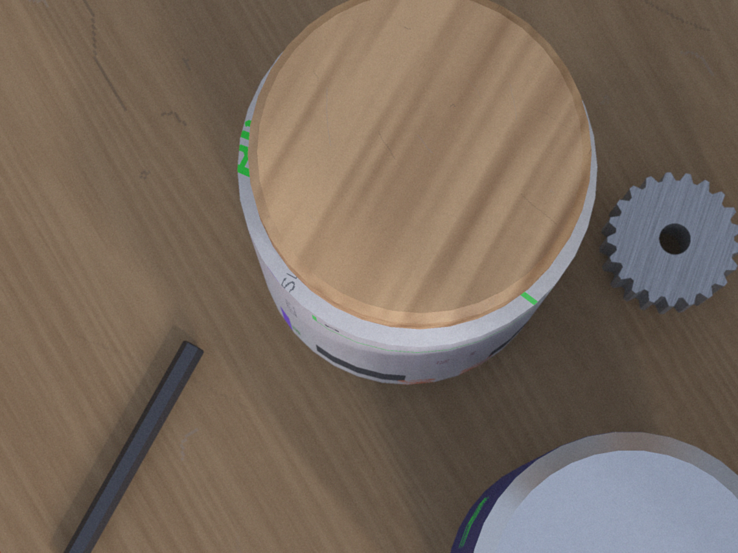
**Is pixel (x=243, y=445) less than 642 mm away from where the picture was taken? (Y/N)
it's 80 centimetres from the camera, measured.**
N

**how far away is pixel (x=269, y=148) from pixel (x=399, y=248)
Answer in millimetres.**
46 mm

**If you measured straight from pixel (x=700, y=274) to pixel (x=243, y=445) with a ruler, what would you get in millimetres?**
173 mm

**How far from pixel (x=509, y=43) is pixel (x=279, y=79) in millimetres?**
66 mm

